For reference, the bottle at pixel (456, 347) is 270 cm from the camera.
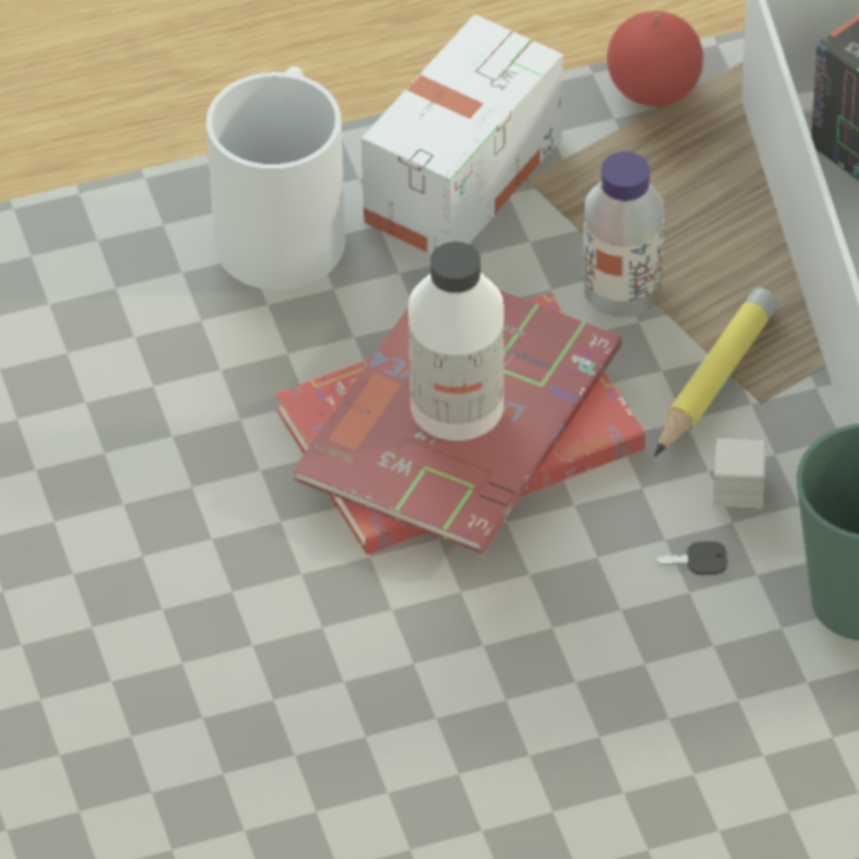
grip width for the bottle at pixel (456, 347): 5 cm
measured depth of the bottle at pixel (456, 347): 270 cm
